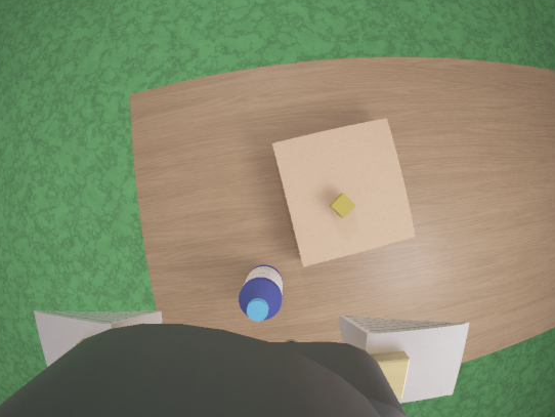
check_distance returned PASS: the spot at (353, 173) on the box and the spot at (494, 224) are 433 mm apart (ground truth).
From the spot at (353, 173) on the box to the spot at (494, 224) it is 433 mm.
